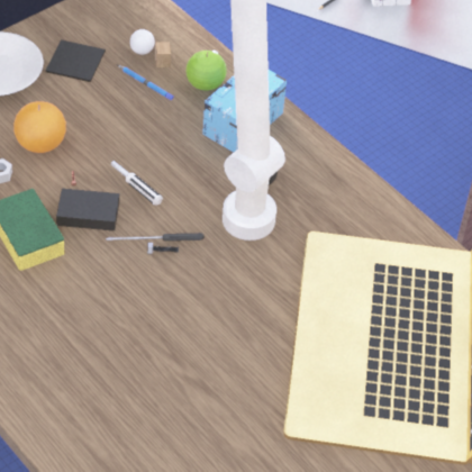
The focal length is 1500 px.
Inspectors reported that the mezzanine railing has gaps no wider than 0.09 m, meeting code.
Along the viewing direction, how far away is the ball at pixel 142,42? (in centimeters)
Roughly 242 cm from the viewpoint.
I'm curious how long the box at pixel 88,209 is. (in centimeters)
About 9 cm, I think.
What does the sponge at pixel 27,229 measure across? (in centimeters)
8 cm, roughly.
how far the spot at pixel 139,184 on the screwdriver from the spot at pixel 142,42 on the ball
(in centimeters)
That's roughly 30 cm.
